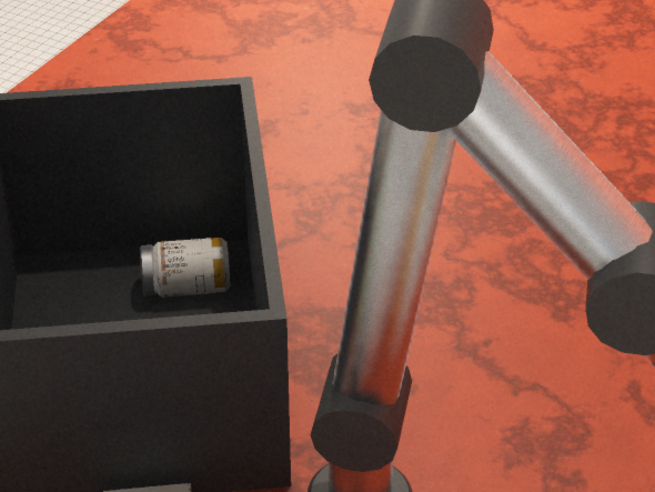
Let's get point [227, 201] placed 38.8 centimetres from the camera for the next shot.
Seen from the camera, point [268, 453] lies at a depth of 123.4 centimetres.
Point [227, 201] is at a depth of 152.4 centimetres.
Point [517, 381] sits 138.1 centimetres from the camera.
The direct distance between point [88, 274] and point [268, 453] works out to 39.1 centimetres.
